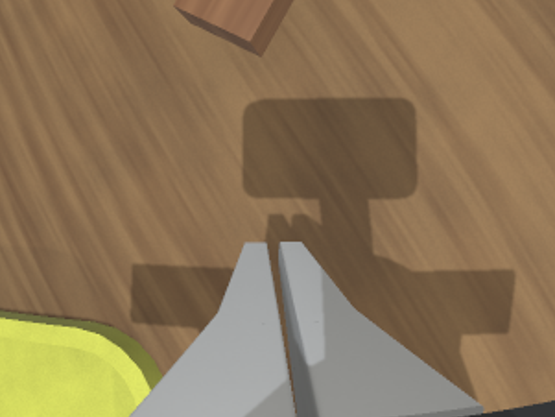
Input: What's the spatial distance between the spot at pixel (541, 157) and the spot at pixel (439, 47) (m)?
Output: Estimated: 0.049 m.
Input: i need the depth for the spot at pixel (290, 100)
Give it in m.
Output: It's about 0.181 m away.
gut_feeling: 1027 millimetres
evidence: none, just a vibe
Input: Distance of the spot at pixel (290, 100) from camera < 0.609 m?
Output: Yes.
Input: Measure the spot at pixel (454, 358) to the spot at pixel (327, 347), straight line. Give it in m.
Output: About 0.103 m apart.
